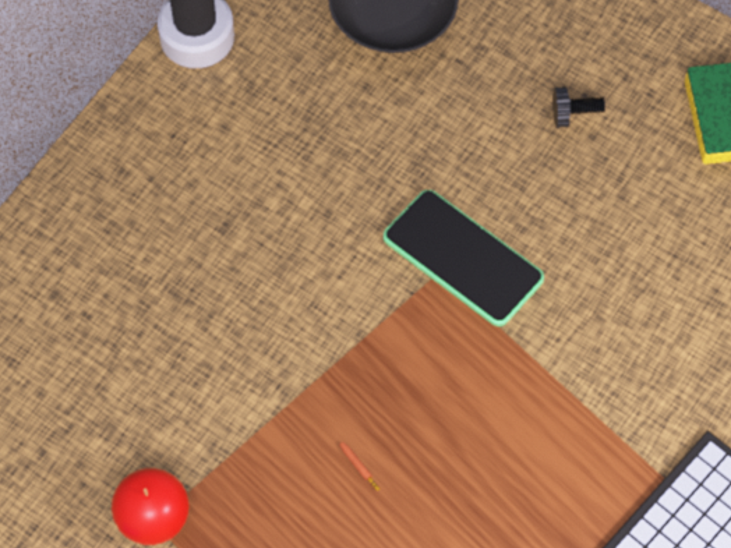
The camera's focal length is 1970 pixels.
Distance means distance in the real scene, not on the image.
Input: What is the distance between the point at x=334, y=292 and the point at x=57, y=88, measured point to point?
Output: 0.93m
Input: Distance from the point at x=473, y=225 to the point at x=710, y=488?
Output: 0.33m
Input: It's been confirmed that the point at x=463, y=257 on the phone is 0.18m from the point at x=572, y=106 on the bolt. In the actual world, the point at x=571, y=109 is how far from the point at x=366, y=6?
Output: 0.23m
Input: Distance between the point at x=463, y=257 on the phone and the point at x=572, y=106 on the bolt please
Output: 0.18m
